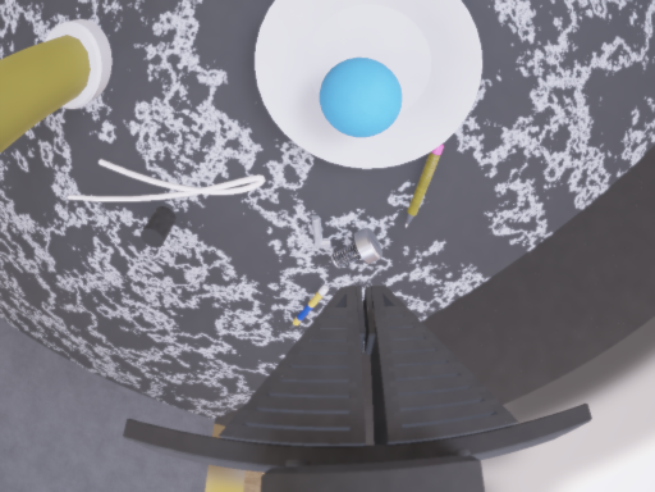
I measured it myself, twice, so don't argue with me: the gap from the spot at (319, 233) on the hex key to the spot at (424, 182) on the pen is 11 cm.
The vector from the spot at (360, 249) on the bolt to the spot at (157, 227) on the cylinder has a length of 19.2 cm.
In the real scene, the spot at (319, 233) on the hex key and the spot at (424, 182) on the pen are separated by 11 cm, point to point.
